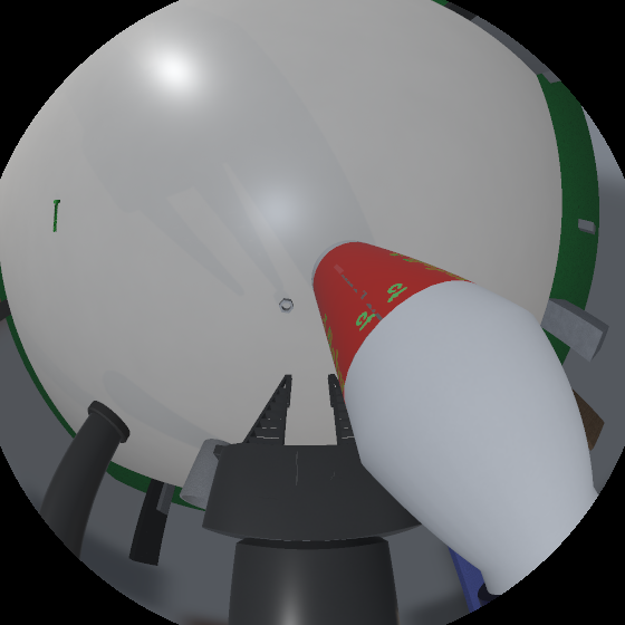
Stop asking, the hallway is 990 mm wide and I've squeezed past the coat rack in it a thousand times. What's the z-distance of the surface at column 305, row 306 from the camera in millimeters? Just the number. 161
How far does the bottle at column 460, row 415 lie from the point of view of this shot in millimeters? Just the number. 22
